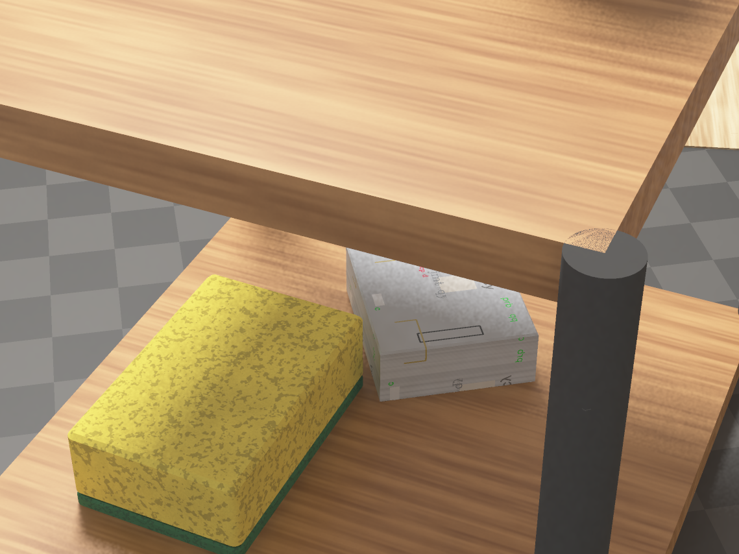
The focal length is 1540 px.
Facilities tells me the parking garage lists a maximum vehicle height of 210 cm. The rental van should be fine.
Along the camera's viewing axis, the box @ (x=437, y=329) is 65.7 cm out.
